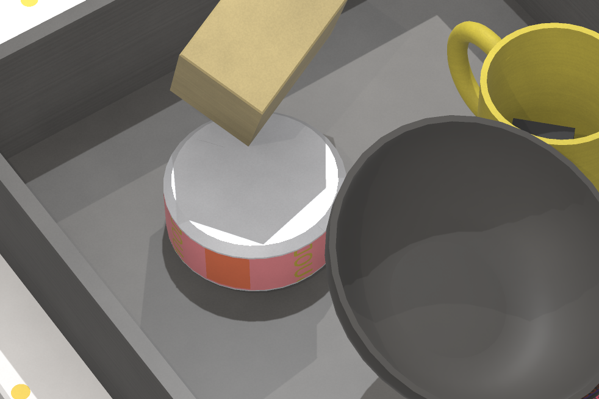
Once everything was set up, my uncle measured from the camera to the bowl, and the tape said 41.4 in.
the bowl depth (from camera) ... 41.4 in
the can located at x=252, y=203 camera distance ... 42.9 in
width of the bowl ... 5.2 in
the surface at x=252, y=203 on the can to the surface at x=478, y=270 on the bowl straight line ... 4.2 in
